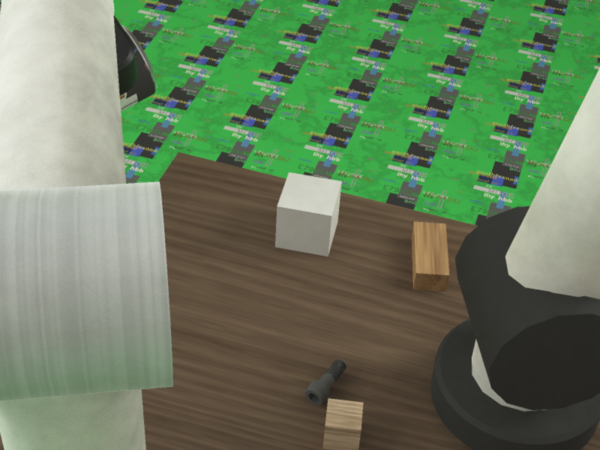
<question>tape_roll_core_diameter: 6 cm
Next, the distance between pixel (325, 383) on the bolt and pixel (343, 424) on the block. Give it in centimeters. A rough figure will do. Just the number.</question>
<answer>6</answer>
